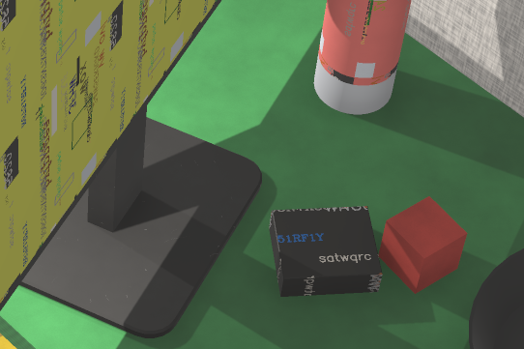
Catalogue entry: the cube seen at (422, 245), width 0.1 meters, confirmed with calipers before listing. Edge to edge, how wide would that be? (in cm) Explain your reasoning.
Actual size ≈ 10.0 cm (your figure)
There's nothing to calculate: the width is 10.0 cm.
